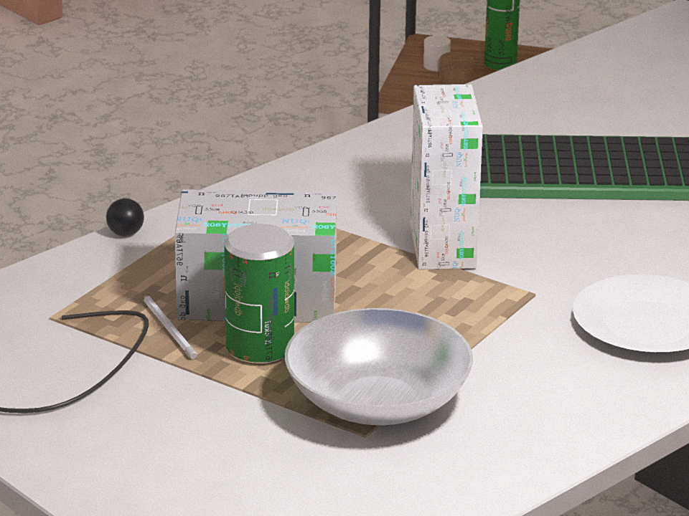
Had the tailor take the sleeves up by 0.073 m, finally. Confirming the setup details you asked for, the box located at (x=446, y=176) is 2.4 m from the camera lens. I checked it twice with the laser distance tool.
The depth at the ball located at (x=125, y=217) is 2.48 m.
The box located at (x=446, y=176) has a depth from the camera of 2.4 m.
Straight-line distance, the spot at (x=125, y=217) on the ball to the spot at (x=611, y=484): 0.6 m.
